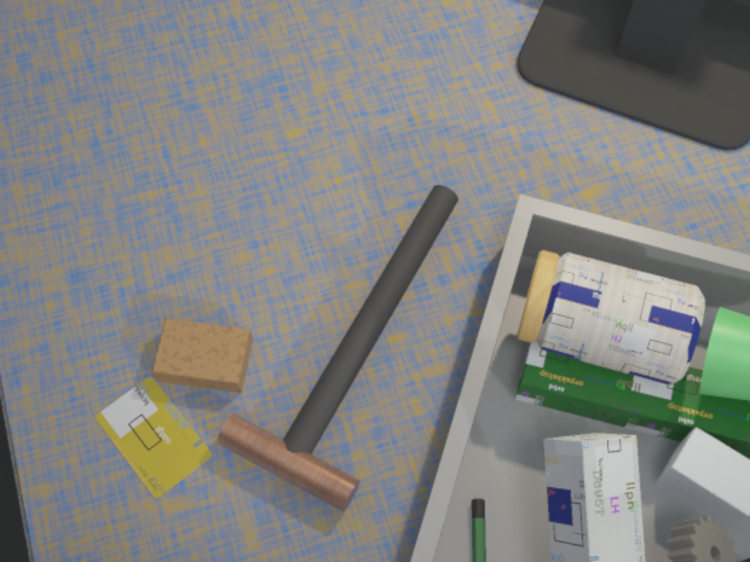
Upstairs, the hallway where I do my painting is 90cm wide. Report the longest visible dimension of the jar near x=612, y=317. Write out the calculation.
Distance ≈ 71.4 cm
Edge pixels: (529, 293), (697, 339)
Apparent size = √((697 − 529)² + (339 − 293)²) = 174 px
Focal length ≈ 1020 px
Actual size = distance × apparent size / focal length = 71.4 × 174 / 1020 = 12.2 cm
